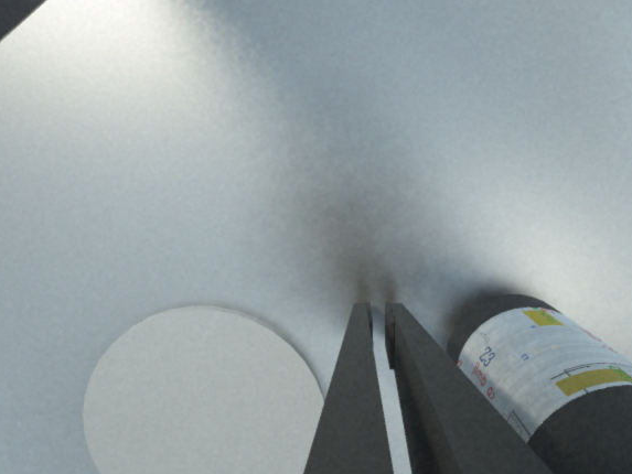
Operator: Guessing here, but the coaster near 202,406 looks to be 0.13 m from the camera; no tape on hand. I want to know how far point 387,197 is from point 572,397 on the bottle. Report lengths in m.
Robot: 0.085 m
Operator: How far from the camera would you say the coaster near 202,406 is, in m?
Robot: 0.173 m
